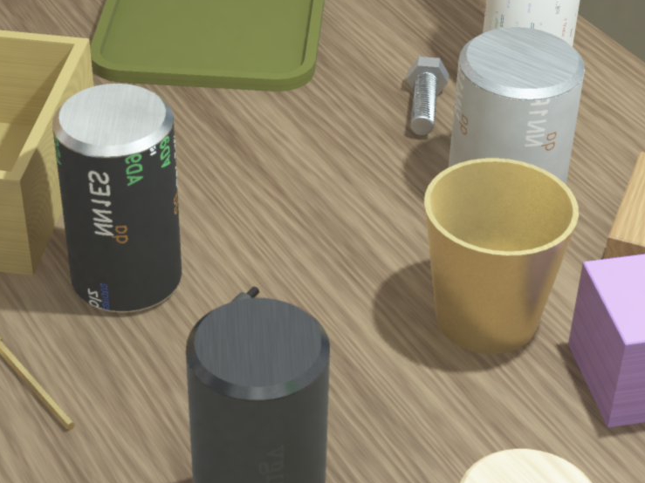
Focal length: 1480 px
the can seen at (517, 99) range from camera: 0.851 m
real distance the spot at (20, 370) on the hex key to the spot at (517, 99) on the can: 0.321 m
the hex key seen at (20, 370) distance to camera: 0.817 m
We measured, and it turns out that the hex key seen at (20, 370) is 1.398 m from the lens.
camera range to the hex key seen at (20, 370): 1.398 m
